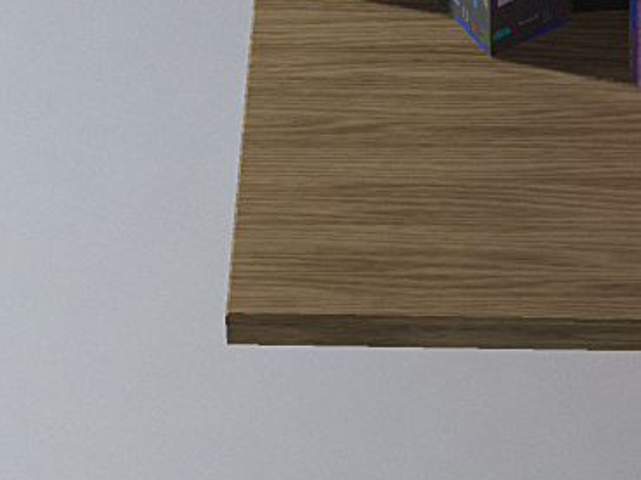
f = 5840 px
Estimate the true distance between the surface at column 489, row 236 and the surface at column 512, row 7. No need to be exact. 18 cm.
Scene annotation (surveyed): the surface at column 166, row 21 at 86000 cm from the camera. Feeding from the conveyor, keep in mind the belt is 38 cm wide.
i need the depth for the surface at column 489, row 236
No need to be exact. 377 cm.
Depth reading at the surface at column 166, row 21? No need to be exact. 86000 cm can't be right. It looks like about 496 cm.
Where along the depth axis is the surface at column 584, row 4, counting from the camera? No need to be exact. 392 cm.
